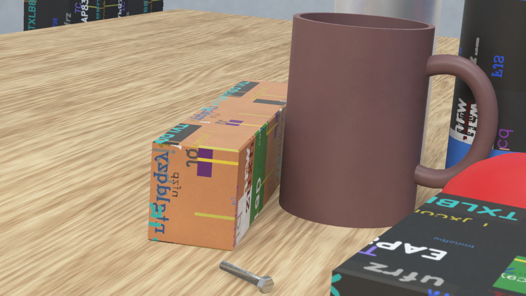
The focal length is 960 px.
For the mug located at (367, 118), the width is 104 mm.
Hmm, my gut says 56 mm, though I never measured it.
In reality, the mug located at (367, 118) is 104 mm wide.
